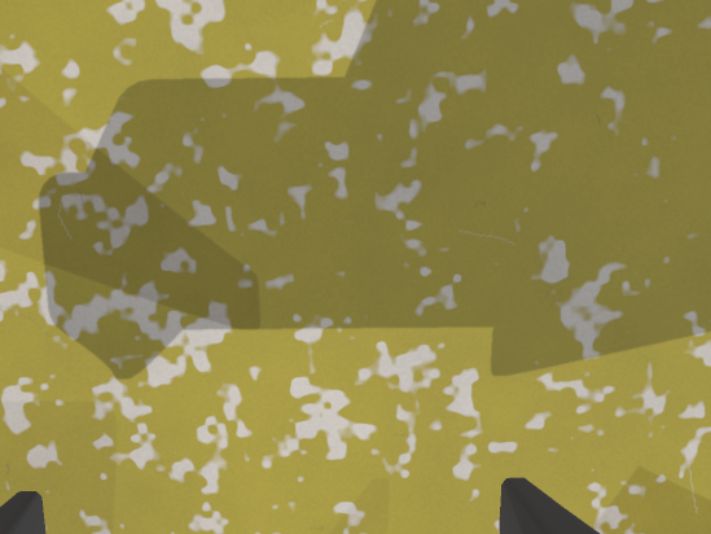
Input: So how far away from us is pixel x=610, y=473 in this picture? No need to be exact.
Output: That's 0.2 metres.
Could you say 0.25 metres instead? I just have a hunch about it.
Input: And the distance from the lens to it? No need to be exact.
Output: Approximately 0.2 metres.
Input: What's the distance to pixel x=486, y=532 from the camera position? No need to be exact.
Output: The depth is 0.21 metres.
